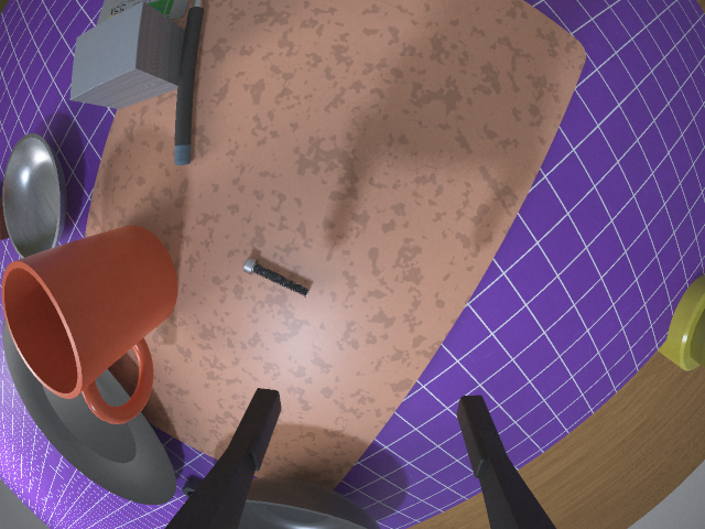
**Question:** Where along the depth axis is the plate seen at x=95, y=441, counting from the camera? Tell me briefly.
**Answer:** 0.231 m, roughly.

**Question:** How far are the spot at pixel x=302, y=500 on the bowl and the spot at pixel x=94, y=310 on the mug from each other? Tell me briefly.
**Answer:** 0.166 m or so.

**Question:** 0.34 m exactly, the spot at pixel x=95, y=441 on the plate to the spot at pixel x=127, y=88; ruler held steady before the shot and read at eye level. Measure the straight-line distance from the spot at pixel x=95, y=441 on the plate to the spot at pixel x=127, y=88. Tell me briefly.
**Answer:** Based on your figure, 0.34 m.

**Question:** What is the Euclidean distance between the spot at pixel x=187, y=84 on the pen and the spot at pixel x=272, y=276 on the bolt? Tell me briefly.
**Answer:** 0.118 m

